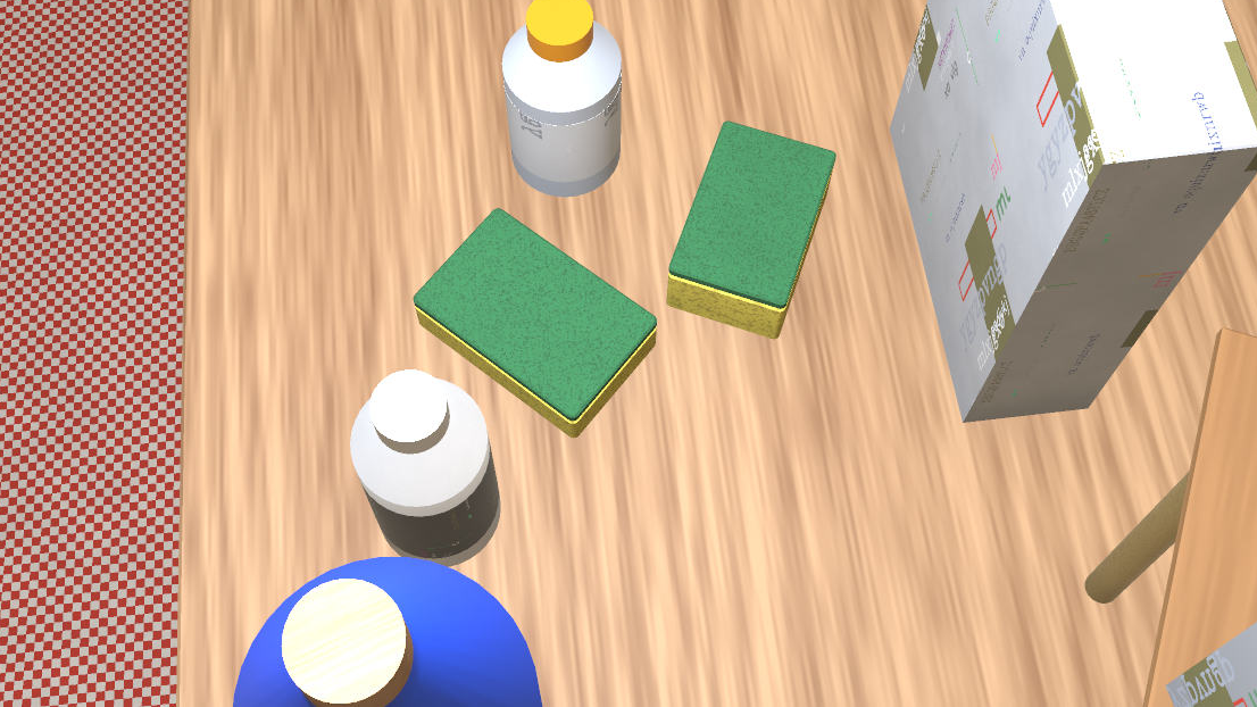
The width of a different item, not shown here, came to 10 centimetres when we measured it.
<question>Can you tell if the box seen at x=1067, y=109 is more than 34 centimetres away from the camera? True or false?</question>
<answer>true</answer>
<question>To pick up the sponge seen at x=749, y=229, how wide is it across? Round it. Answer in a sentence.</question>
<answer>The width of the sponge seen at x=749, y=229 is 6 centimetres.</answer>
